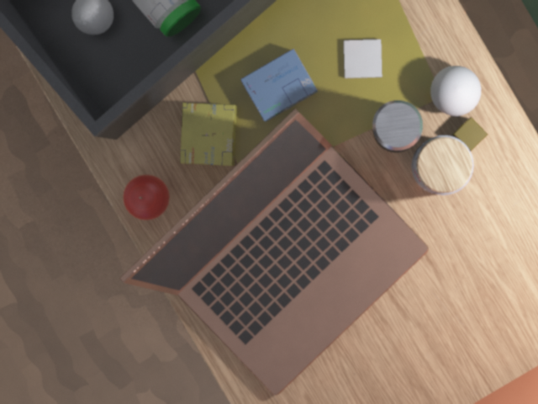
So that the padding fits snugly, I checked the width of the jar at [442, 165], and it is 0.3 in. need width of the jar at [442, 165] About 0.3 ft, going by the photo. Is 0.3 in a typo?
